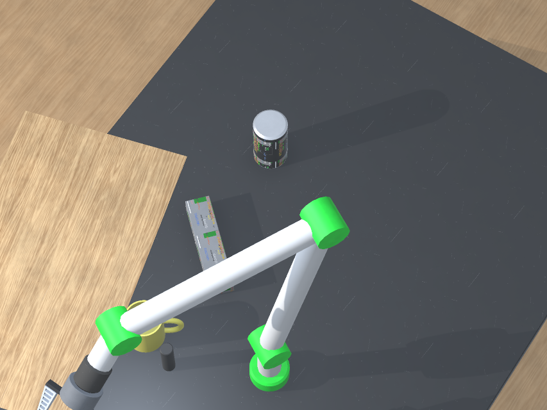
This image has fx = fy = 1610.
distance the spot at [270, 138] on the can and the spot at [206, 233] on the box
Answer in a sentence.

That's roughly 22 cm.

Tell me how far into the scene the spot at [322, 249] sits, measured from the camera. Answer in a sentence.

The camera is 252 cm from the spot at [322, 249].

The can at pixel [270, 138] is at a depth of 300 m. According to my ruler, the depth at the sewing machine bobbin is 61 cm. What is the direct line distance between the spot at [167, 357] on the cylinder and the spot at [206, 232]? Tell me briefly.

About 27 cm, straight-line.

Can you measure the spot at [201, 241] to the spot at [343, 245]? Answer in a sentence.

It comes to 27 cm.

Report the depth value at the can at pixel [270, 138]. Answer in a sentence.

About 303 cm, going by the photo. Is 300 m a typo?

